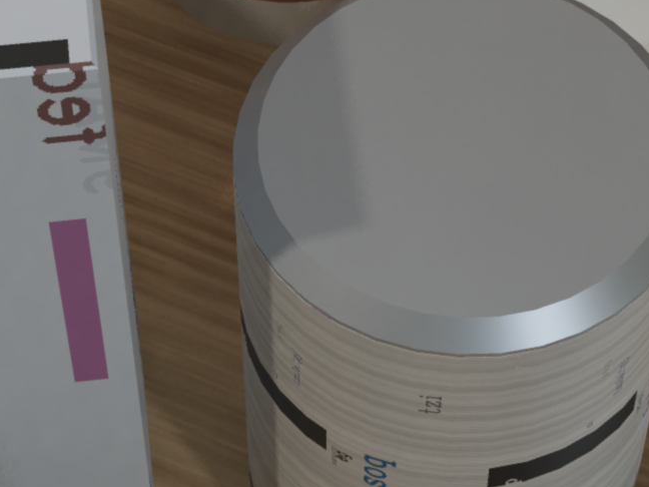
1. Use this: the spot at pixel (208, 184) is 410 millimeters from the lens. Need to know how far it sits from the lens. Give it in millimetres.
410 millimeters
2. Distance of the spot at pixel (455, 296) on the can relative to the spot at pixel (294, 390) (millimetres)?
33 millimeters
